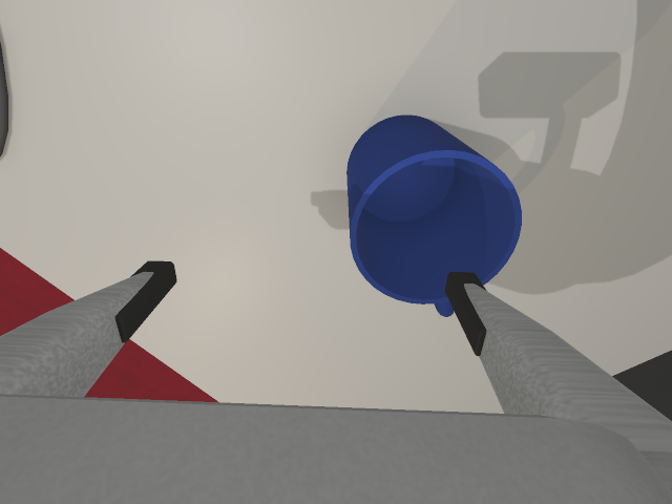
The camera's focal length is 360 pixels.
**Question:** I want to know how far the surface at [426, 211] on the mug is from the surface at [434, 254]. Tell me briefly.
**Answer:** Estimated: 5.6cm.

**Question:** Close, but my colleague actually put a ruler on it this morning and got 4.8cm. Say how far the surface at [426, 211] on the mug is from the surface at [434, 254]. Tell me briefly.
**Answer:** That's given as 4.8cm.

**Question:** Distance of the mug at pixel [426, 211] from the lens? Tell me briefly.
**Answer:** 22.6cm.

